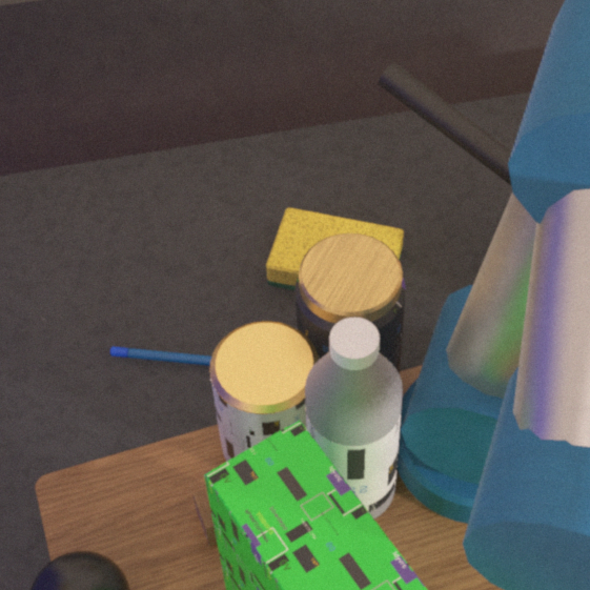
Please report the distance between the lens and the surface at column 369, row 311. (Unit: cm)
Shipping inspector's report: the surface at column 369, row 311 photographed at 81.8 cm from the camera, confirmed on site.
81.8 cm.
